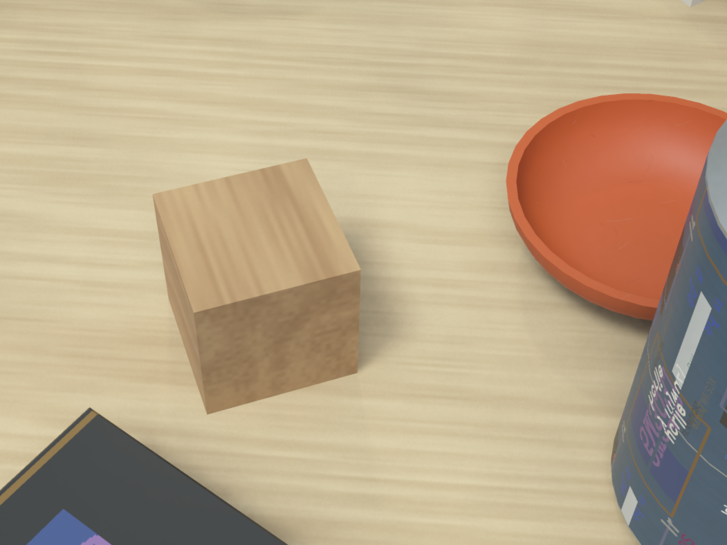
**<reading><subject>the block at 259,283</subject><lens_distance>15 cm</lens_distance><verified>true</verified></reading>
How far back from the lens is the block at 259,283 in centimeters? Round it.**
15

